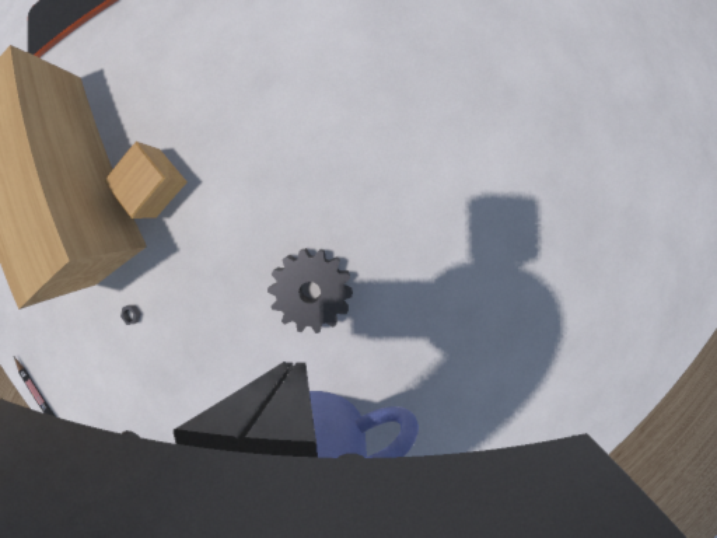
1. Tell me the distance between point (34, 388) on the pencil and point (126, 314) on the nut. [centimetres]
15 cm.
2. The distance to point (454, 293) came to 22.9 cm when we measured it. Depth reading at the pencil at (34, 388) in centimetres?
22.8 cm.
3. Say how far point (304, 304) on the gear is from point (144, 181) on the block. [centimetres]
12 cm.
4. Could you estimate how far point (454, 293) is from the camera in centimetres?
22.9 cm.
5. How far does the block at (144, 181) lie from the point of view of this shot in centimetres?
18.2 cm.
